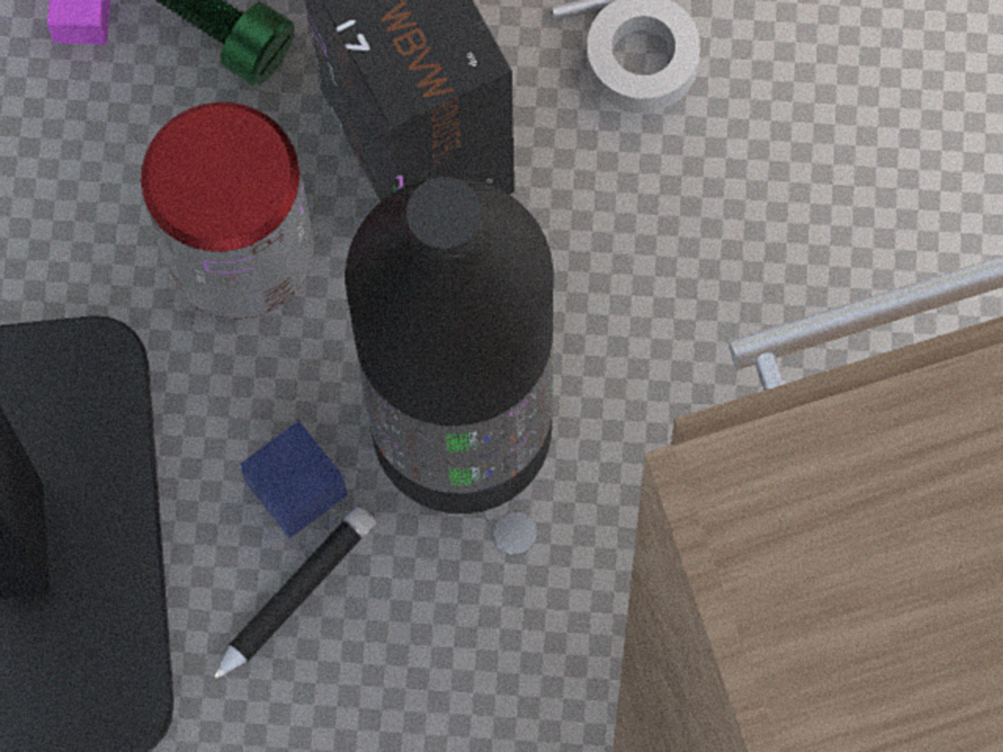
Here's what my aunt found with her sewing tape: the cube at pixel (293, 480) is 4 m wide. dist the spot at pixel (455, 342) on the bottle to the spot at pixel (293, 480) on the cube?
About 23 centimetres, straight-line.
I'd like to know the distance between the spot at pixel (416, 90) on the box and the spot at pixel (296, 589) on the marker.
The distance is about 25 centimetres.
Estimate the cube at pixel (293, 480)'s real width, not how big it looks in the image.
That 4 m doesn't fit this picture. I'd estimate 4 centimetres.
